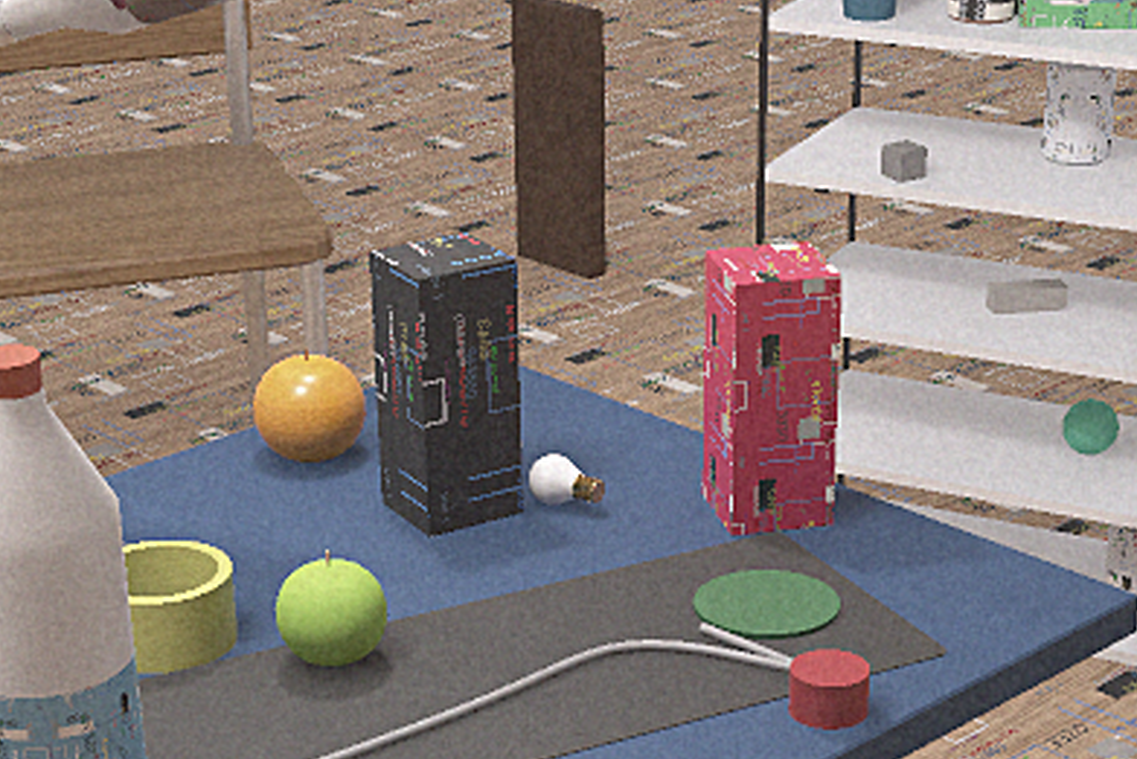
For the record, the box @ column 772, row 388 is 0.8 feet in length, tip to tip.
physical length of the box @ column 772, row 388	0.8 feet
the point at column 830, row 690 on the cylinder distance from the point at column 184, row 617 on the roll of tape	1.7 feet
